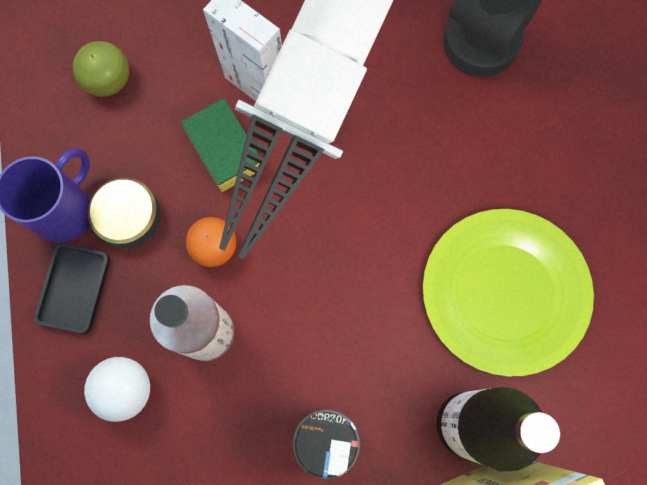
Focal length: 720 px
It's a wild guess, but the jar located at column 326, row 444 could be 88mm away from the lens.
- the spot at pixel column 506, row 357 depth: 859mm
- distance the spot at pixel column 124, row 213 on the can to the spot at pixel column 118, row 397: 226mm
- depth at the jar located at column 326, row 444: 715mm
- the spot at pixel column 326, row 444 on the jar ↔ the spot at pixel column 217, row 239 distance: 277mm
